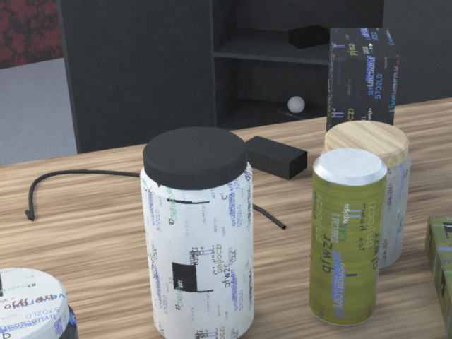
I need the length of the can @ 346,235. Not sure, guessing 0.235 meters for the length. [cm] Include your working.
Depth ≈ 55.0 cm
Edges: (344, 326), (350, 148)
Apparent size = √((350 − 344)² + (326 − 148)²) = 178 px
Focal length ≈ 720 px
Real size = depth × apparent size / focal length = 55.0 × 178 / 720 = 13.6 cm
